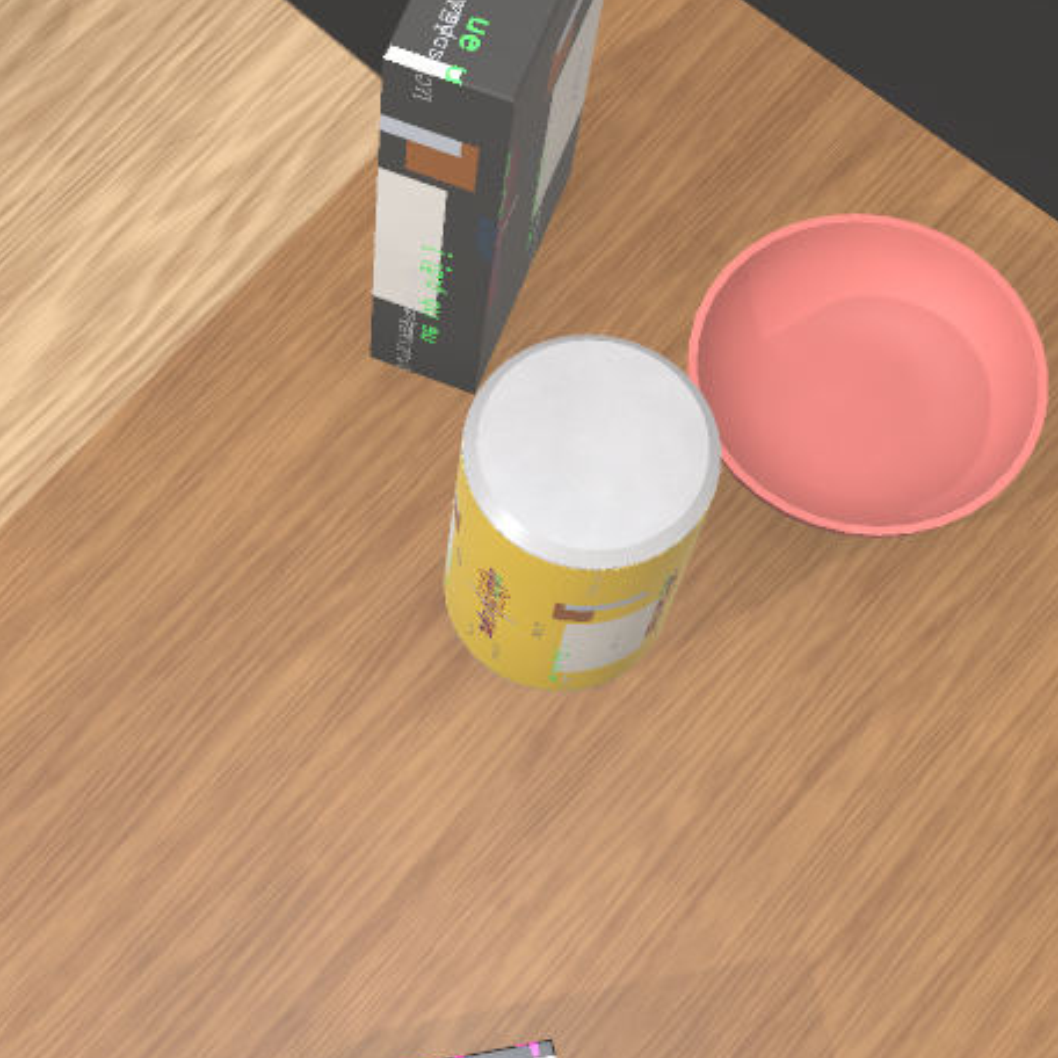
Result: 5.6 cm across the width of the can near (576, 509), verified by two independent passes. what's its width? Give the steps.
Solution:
Actual size = 5.6 cm, as given
Answer: 5.6 cm
